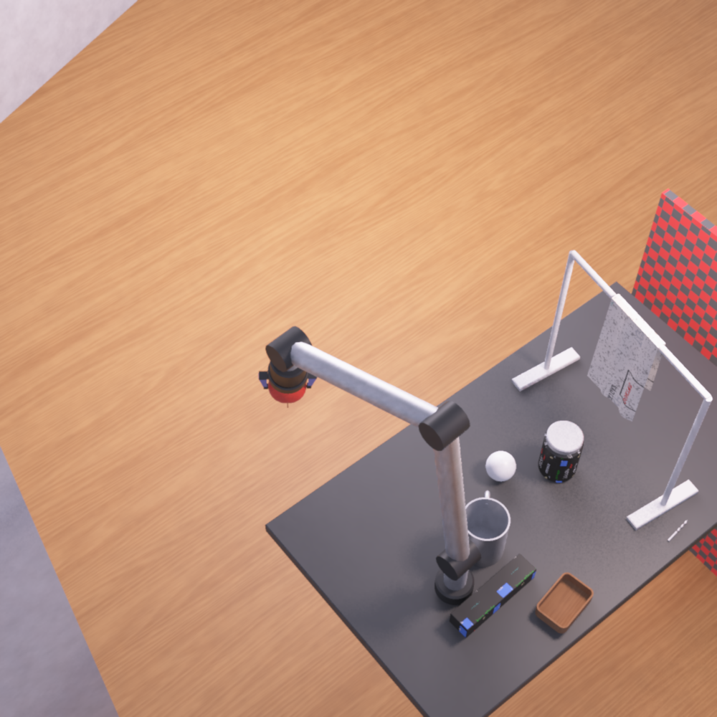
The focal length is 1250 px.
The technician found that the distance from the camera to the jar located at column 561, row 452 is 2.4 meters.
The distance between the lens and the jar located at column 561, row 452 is 2.4 meters.
